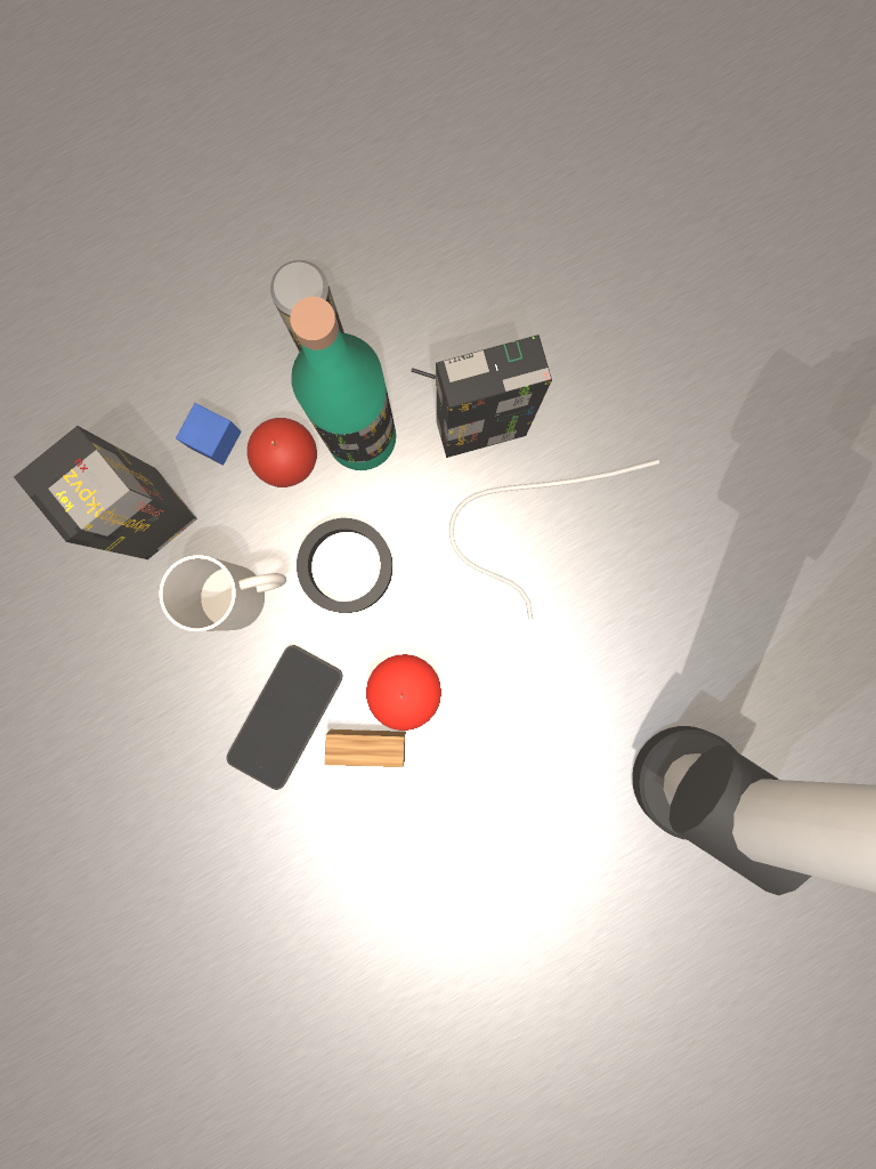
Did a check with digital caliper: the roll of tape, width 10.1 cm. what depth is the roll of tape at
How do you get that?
Actual size ≈ 10.1 cm (your figure)
Opposite edges: (297, 565), (392, 565)
Size in pixels = 392 − 297 = 95 px
Focal length ≈ 720 px
Distance = focal length × actual size / size in pixels = 720 × 10.1 / 95 = 76.5 cm
